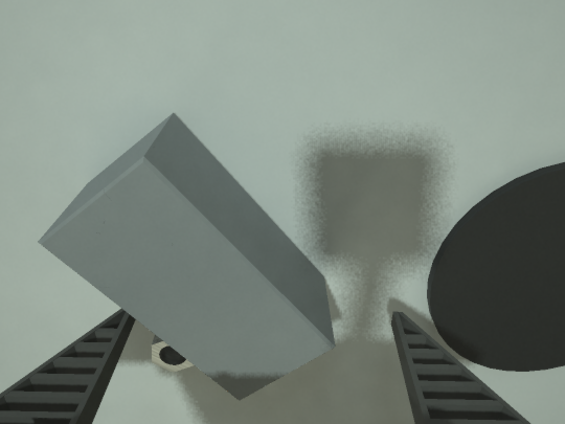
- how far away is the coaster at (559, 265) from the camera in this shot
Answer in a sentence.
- It's 15.8 cm away.
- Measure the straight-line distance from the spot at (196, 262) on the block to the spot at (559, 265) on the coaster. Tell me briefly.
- Straight line: 12.9 cm.
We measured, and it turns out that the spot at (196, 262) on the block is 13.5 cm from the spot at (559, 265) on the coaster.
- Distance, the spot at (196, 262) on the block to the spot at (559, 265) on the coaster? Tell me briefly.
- From what you told me, 13.5 cm.
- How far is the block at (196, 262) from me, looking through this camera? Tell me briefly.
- Depth: 12.1 cm.
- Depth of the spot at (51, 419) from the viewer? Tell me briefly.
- Depth: 11.6 cm.
